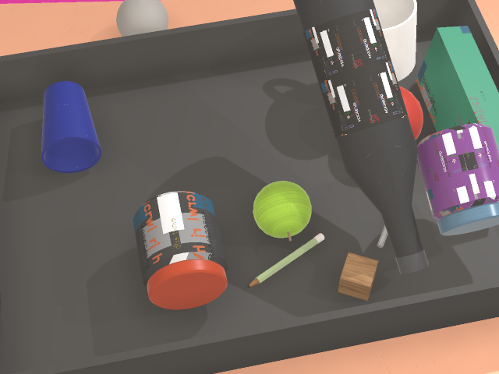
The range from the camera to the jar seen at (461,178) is 0.87m.
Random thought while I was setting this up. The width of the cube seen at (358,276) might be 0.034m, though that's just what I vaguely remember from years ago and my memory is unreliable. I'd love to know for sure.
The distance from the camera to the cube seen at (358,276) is 0.918m.
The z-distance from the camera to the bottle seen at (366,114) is 0.87m.
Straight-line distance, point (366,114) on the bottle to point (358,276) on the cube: 0.168m.
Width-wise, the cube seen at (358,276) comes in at 0.032m.
